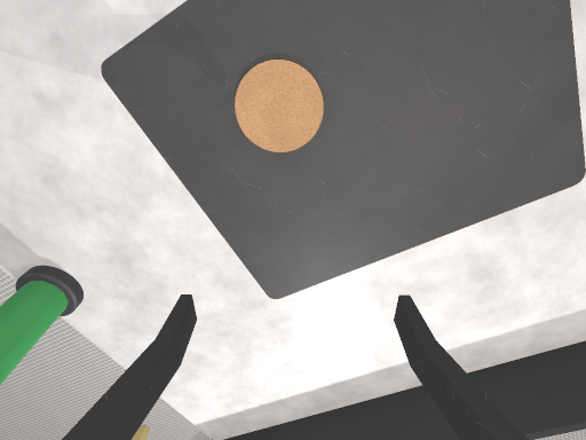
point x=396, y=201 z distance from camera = 41 cm
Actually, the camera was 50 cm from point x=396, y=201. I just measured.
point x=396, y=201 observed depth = 50 cm
